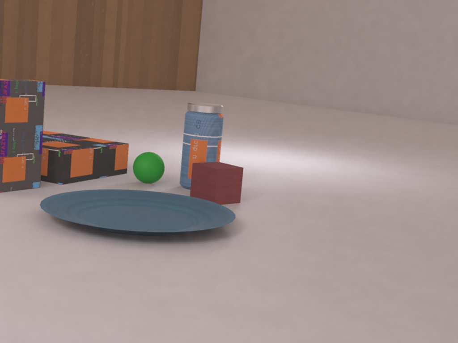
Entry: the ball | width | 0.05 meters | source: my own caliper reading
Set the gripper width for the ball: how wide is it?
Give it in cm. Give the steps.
True size = 5.0 cm, as given
So the width is 5.0 cm.
